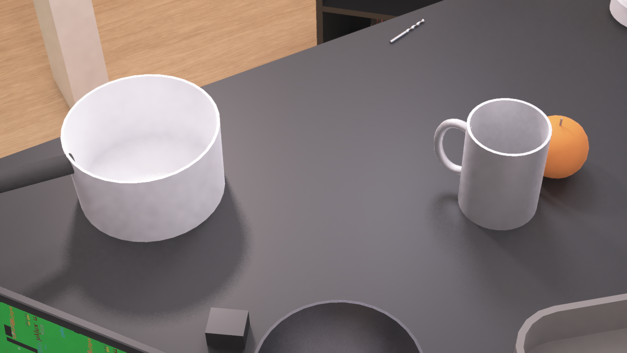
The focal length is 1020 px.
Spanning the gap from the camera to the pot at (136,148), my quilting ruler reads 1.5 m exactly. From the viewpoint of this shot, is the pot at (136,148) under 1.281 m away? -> No
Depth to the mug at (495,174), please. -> 1.311 m
